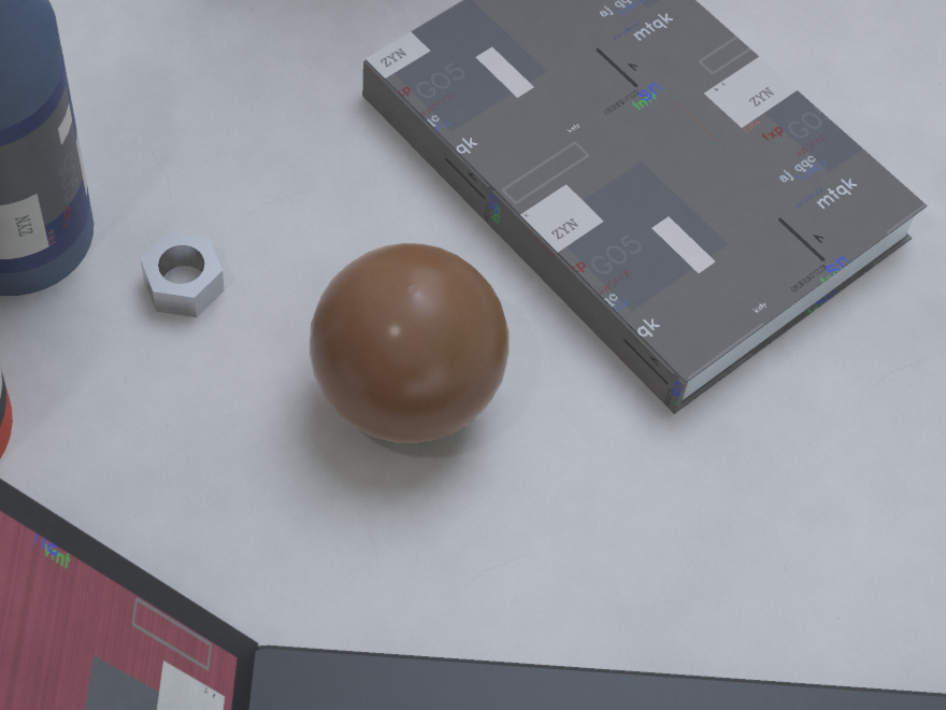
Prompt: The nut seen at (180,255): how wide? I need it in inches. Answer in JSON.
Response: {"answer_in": 1}

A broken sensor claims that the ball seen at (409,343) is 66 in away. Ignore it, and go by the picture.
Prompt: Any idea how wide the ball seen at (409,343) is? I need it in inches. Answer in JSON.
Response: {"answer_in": 2.6}

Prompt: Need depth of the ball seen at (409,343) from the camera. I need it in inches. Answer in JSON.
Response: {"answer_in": 23.4}

